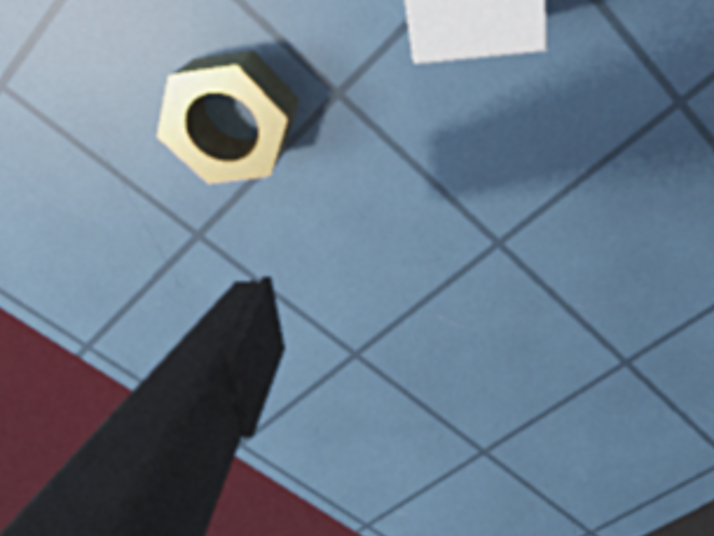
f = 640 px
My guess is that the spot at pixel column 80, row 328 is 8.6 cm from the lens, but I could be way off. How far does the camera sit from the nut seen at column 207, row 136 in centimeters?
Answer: 15.6
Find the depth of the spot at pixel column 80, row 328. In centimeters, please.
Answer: 20.4
